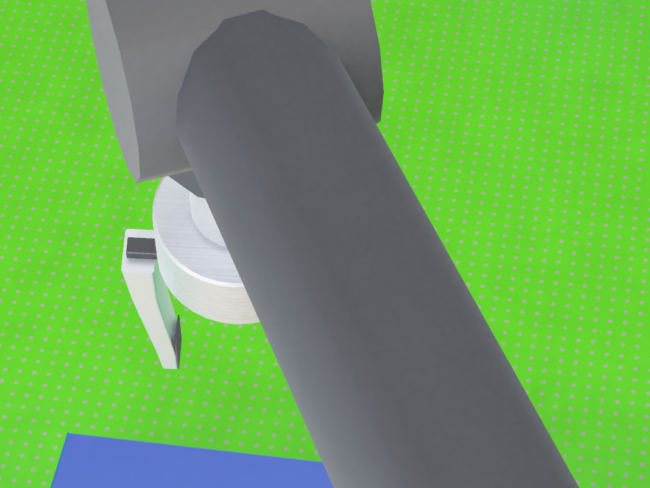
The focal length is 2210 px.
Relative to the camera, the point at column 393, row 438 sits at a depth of 0.71 m.
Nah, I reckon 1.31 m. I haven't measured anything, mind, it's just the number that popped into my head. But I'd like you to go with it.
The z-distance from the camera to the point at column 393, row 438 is 0.71 m.
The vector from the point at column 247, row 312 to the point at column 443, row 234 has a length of 1.57 m.
